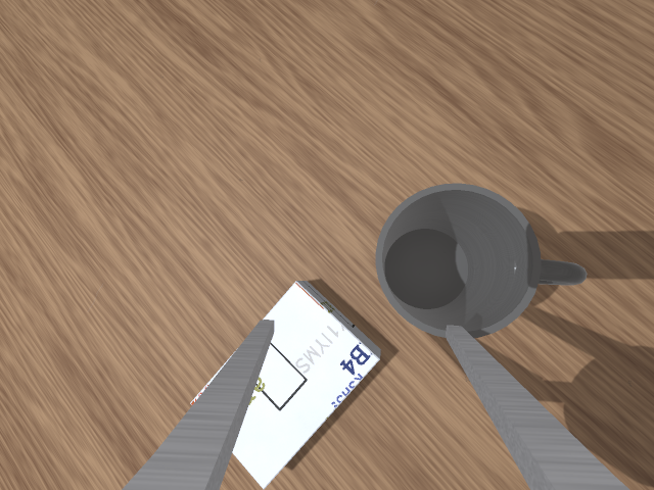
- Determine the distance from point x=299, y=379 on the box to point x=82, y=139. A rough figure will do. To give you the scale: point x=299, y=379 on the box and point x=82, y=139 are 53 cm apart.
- 53 cm
